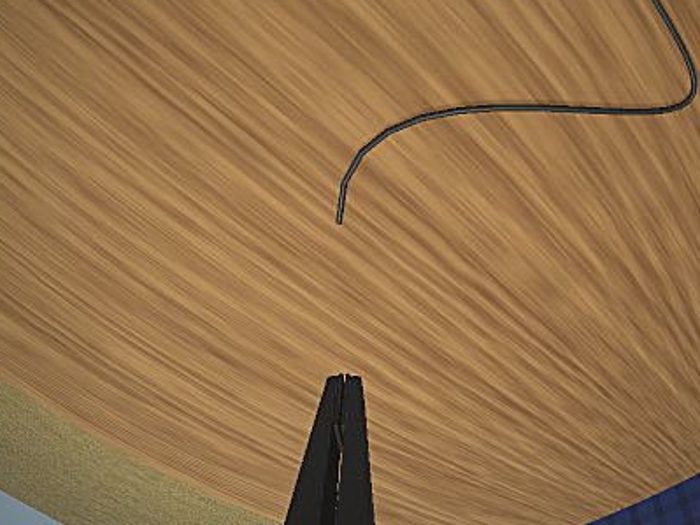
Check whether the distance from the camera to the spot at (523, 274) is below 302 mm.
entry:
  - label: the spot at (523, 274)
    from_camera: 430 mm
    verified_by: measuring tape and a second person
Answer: no
